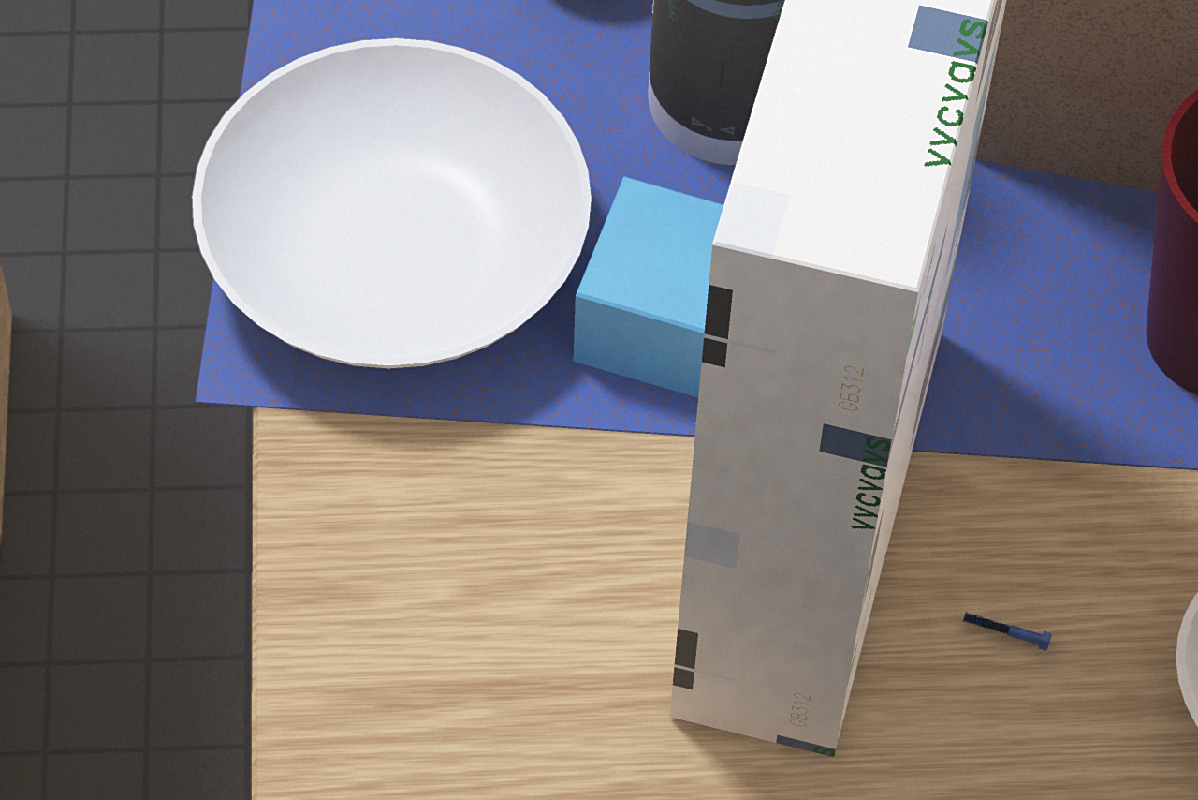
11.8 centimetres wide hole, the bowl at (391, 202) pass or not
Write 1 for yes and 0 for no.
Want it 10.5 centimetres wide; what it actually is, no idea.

0

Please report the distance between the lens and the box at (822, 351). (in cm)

Depth: 97.7 centimetres.

